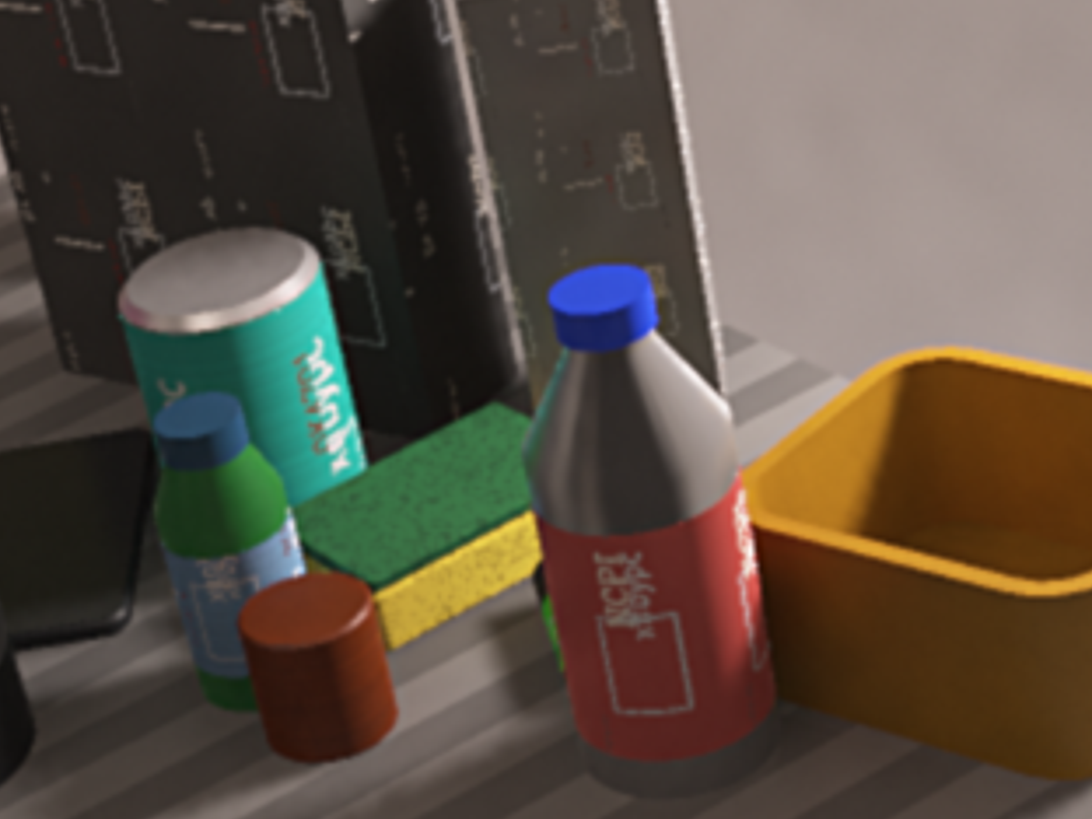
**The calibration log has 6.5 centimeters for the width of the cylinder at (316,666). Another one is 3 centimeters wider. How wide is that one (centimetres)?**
It works out to 9.5 centimeters.

